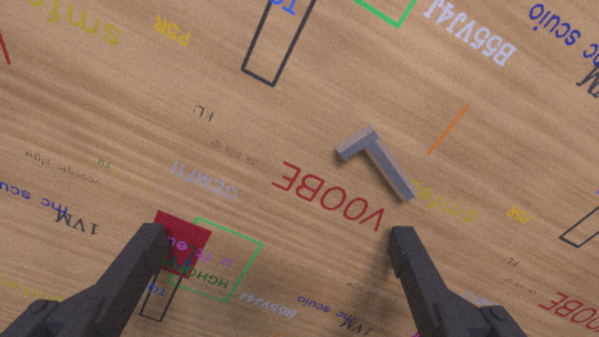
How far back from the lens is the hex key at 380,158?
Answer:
about 112 mm
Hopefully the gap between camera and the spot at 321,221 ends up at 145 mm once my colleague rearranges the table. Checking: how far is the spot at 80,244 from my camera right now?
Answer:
about 148 mm
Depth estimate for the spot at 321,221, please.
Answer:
about 135 mm
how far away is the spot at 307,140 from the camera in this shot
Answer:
about 116 mm
